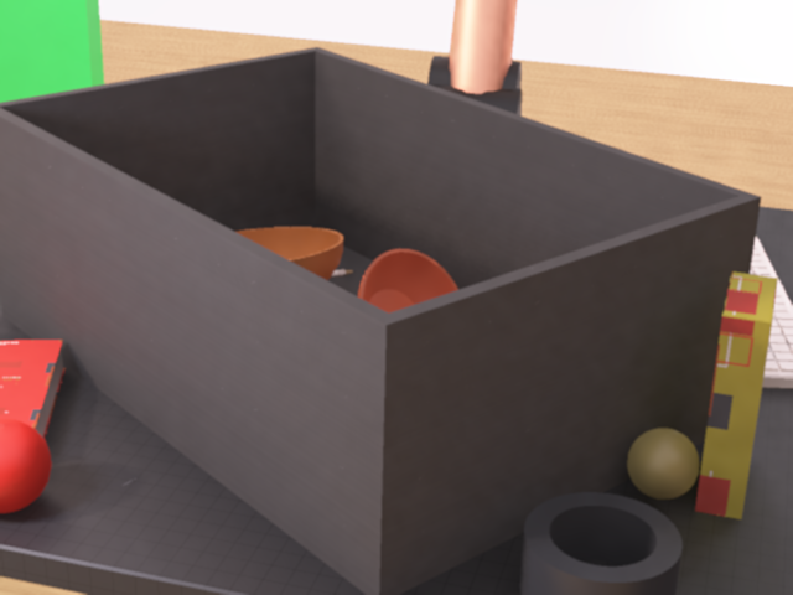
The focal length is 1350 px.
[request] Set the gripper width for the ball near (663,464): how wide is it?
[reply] Around 5.5 centimeters, I'd say.
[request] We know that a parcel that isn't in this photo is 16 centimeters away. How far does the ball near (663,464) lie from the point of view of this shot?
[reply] Close to 106 centimeters.
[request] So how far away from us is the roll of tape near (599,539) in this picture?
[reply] Depth: 100.6 centimeters.
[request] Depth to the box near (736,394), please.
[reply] That's 102.7 centimeters.
